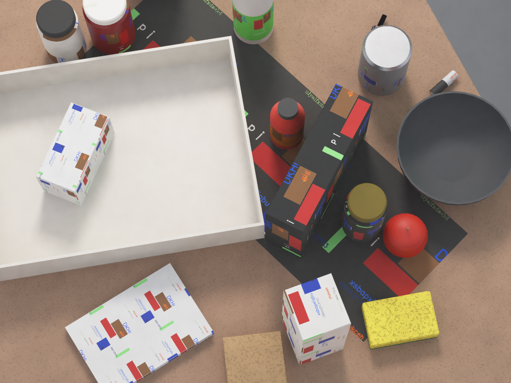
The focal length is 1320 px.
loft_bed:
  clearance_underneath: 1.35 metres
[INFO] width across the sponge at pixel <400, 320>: 0.07 metres.
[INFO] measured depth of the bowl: 2.01 metres.
